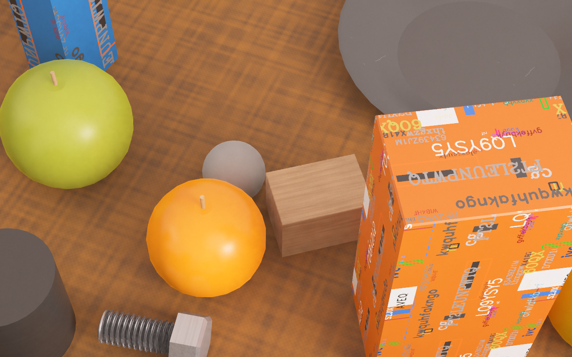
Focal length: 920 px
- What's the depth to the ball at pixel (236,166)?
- 0.559m
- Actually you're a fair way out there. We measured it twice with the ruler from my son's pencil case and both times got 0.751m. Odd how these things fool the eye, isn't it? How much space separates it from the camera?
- 0.751m
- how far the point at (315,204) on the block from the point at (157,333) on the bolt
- 0.159m
